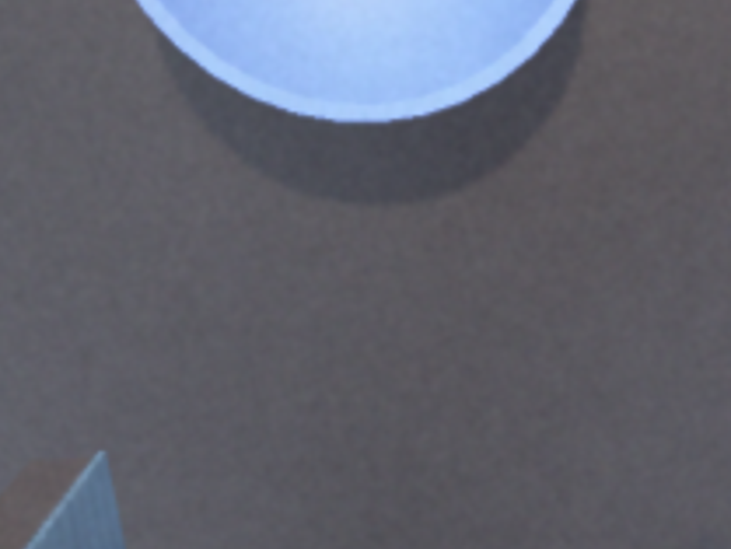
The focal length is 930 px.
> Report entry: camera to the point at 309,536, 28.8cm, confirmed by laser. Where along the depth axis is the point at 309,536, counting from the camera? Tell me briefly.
The range from the camera to the point at 309,536 is 28.8cm.
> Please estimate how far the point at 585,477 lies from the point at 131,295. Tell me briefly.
Going straight from the point at 585,477 to the point at 131,295 covers 13.7cm.
